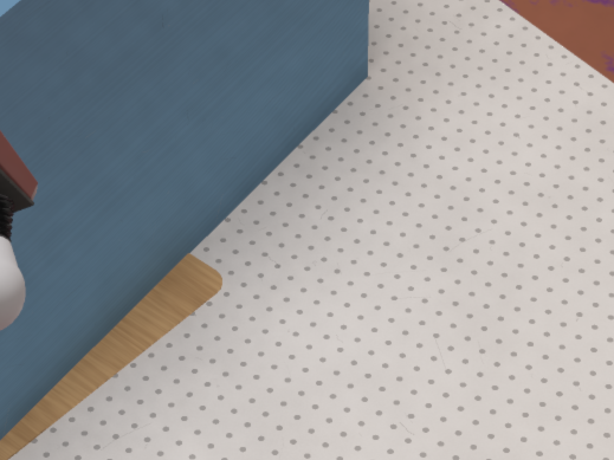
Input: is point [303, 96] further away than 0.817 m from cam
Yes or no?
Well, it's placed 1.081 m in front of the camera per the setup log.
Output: Yes
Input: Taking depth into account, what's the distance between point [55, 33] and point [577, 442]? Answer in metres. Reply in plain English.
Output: From point [55, 33] to point [577, 442] it is 0.296 m.
